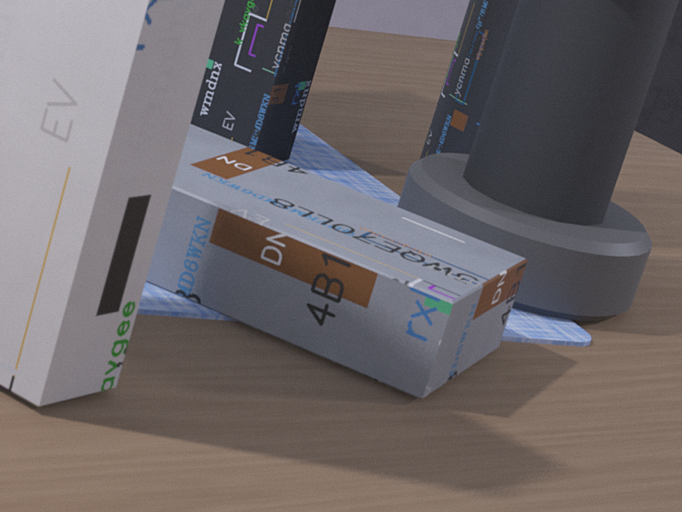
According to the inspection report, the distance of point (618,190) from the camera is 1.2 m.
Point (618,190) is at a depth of 1.2 m.
